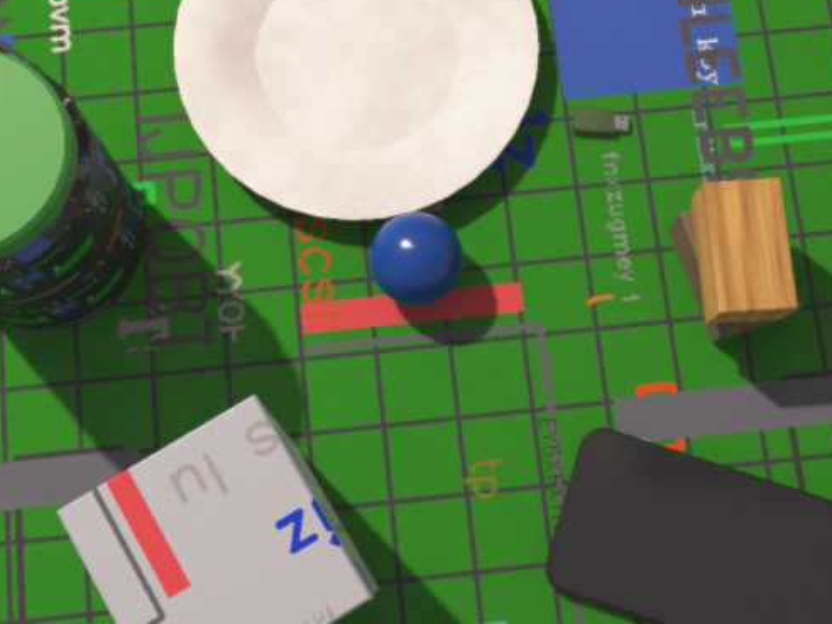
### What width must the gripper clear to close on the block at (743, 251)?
Looks like 3.8 cm.

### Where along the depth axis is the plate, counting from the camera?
Its depth is about 67.2 cm.

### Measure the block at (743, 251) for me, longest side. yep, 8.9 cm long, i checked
It's 8.9 cm long.

